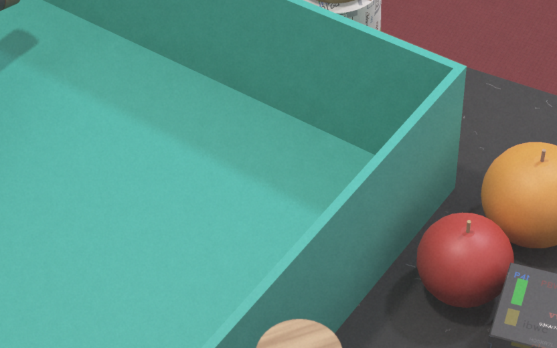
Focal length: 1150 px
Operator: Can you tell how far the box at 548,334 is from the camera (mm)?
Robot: Around 702 mm
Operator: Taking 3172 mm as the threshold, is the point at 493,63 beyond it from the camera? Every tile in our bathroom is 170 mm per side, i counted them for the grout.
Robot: No
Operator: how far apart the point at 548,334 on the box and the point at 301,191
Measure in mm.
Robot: Around 230 mm
